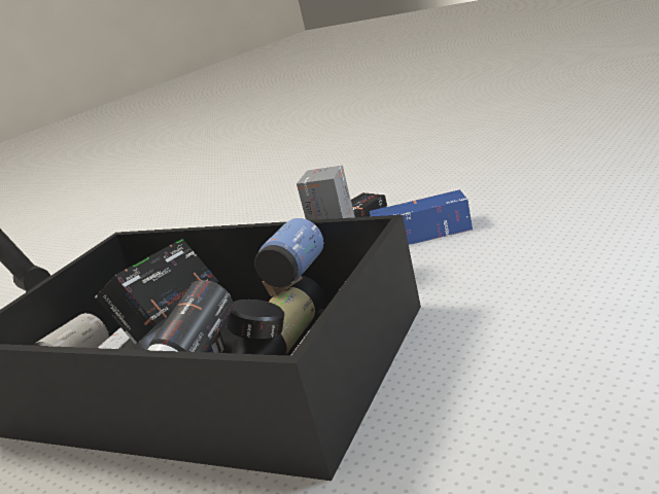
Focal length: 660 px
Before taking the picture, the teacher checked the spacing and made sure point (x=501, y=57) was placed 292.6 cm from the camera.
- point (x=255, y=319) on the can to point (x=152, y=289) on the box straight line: 16.6 cm
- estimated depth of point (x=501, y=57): 292.6 cm
